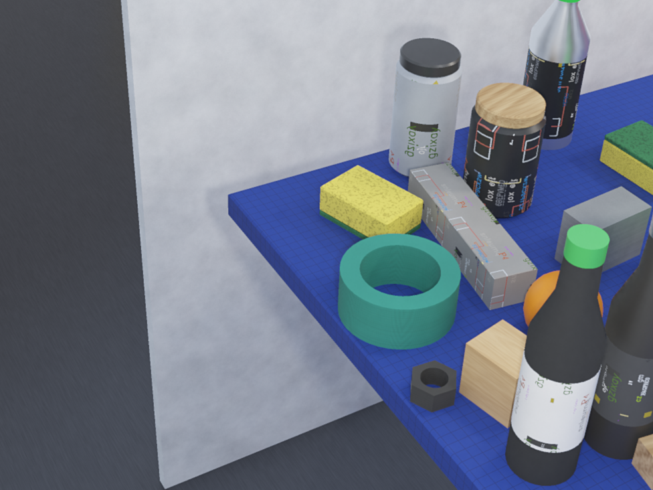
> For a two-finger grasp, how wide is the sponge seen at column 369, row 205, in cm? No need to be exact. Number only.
7
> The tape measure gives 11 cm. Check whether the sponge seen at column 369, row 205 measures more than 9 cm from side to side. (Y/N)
Y.
